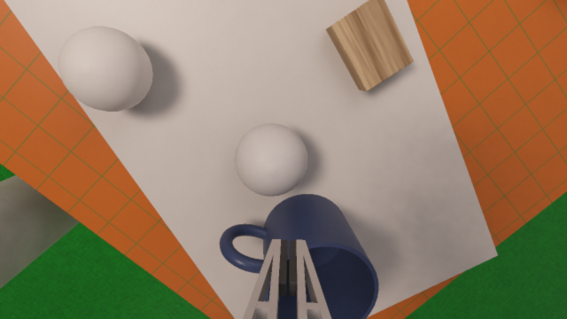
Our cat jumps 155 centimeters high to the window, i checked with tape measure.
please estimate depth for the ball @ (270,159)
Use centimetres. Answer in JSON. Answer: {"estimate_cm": 21.2}
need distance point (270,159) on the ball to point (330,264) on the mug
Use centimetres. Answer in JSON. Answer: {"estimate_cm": 13.8}
